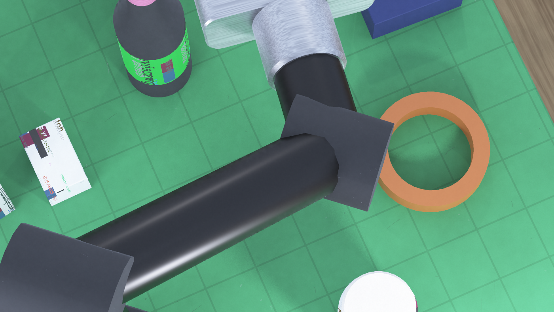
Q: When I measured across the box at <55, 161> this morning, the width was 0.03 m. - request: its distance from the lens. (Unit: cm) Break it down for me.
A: Actual size ~ 3.0 cm (given)
Opposite edges: (34, 171), (75, 152)
Apparent size = sqrt((75 - 34)**2 + (171 - 152)**2) = 45 px
Focal length ~ 1950 px
Depth = focal length * actual size / apparent size = 1950 * 3.0 / 45 = 130.0 cm
